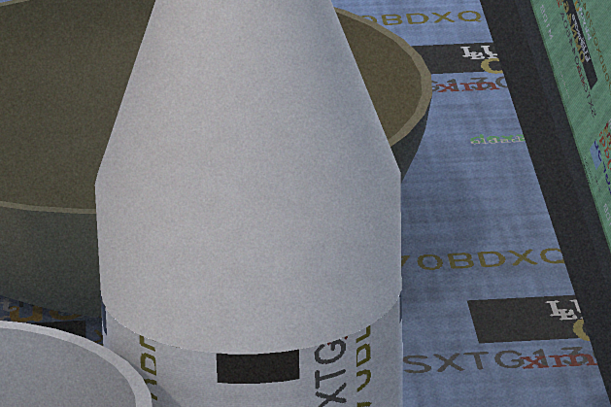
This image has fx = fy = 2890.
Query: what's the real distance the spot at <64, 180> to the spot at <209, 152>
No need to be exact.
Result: about 14 inches
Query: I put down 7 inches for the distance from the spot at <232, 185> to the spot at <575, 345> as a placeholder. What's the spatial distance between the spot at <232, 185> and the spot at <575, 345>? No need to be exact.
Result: about 11 inches
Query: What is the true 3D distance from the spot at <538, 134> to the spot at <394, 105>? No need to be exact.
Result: about 8 inches
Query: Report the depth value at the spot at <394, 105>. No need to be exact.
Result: about 34 inches
